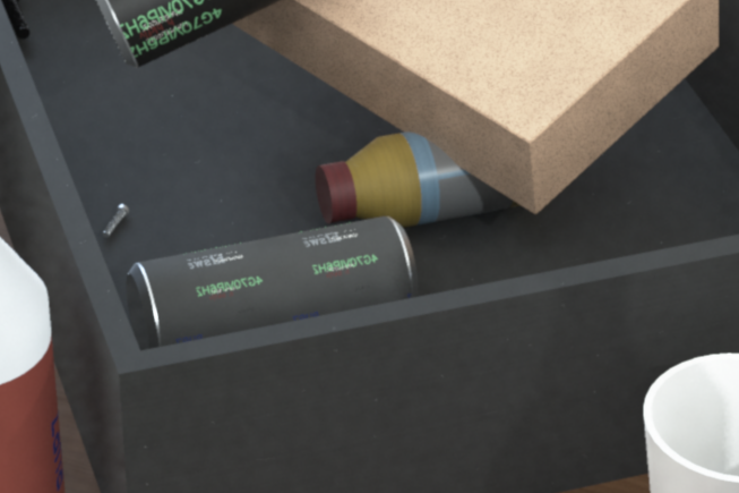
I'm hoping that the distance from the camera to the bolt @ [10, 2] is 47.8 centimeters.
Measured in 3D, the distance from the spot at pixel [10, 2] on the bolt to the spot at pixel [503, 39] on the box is 33.7 centimeters.
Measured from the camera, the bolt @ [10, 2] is 152.2 centimeters away.
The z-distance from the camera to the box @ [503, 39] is 132.6 centimeters.
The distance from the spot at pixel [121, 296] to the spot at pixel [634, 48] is 28.2 centimeters.
